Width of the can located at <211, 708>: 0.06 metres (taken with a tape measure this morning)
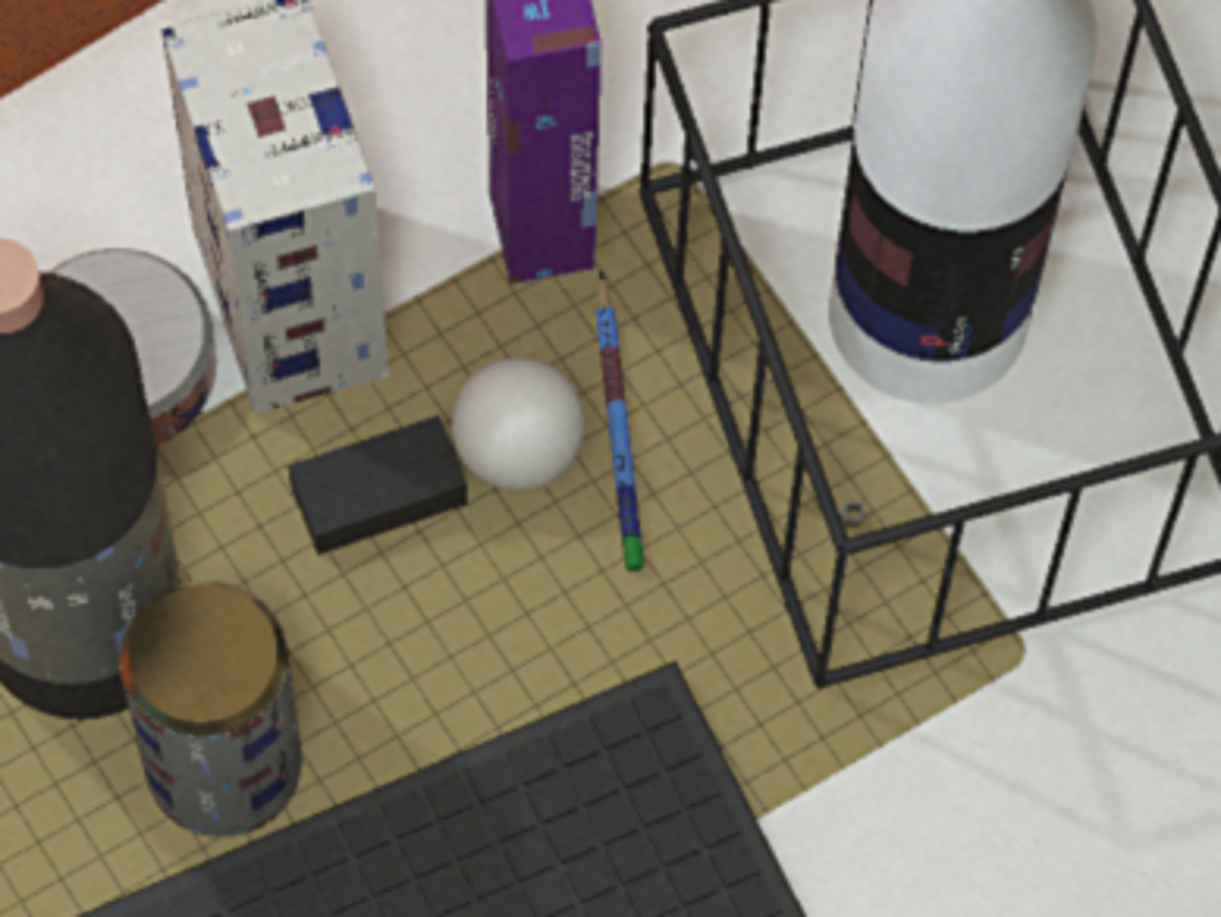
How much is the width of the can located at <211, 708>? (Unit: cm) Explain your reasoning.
Real span: about 6.0 cm, as given
No estimate is needed, so the answer is 6.0 cm.
